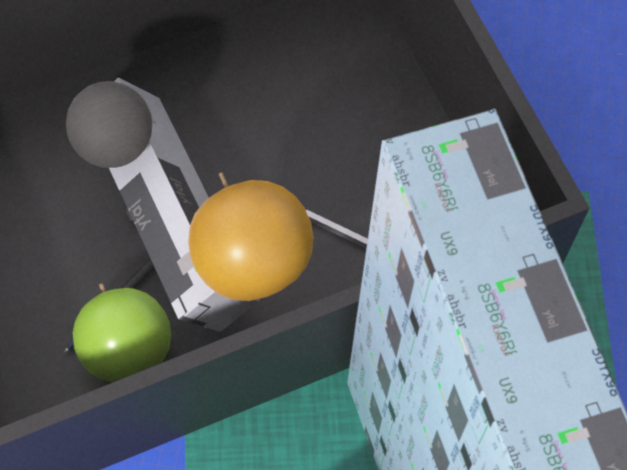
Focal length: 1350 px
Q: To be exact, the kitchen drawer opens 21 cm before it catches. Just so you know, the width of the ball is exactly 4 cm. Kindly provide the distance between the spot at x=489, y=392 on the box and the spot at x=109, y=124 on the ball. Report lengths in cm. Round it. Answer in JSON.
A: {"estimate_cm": 28}
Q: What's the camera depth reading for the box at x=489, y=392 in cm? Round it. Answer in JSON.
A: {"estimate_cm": 41}
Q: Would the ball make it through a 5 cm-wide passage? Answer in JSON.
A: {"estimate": true}
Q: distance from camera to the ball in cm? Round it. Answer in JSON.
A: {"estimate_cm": 63}
